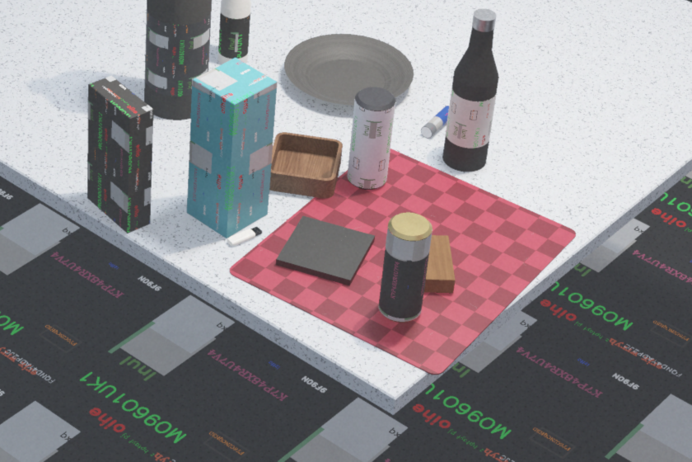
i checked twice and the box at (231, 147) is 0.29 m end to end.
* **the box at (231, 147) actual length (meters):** 0.29
